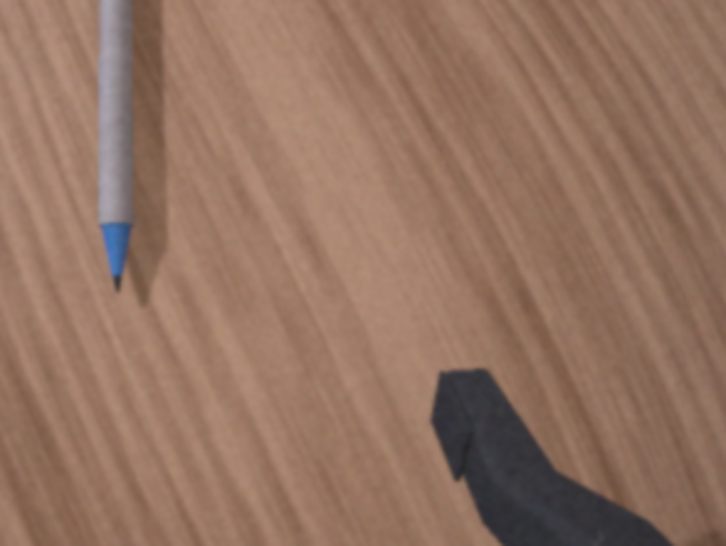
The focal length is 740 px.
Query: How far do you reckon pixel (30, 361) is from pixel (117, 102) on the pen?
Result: 72 millimetres
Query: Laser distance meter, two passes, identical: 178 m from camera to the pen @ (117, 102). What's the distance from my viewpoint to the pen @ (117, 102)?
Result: Roughly 178 millimetres. The 178 m figure must have the wrong number or unit.
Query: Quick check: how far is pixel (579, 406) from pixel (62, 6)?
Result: 183 millimetres
